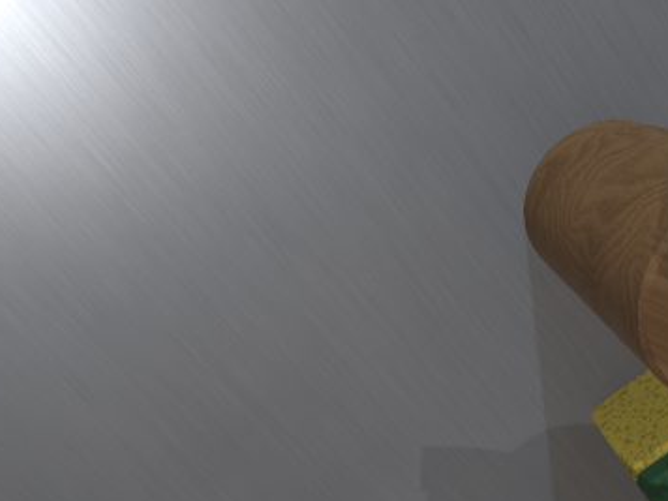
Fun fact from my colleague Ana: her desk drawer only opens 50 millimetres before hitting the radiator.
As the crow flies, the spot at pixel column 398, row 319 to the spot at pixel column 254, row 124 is 55 millimetres.
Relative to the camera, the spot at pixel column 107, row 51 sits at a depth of 156 millimetres.
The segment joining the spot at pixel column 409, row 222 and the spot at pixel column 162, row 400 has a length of 75 millimetres.
